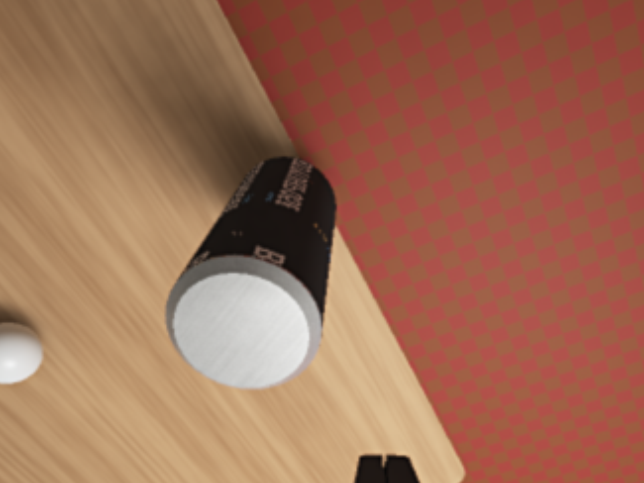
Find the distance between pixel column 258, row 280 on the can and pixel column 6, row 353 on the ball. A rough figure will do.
22 cm.
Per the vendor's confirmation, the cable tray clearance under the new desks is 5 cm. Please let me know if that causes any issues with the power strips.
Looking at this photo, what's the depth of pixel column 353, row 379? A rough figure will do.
34 cm.
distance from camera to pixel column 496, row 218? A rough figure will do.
30 cm.
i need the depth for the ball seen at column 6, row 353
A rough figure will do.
31 cm.
